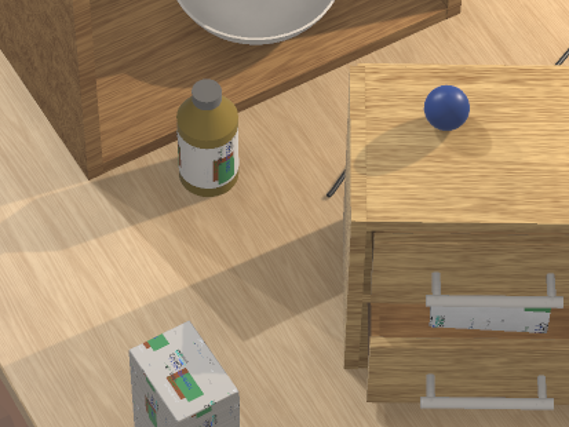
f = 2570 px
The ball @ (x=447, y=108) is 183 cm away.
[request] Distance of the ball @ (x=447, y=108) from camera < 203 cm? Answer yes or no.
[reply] yes
